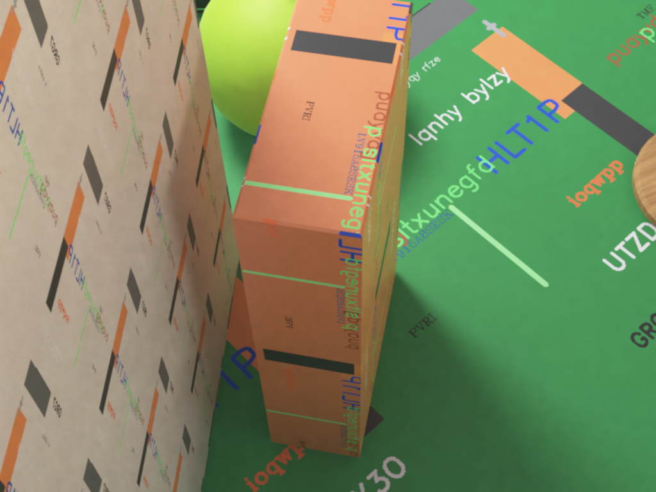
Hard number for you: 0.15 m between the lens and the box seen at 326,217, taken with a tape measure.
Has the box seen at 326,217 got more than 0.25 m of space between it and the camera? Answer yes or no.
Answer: no
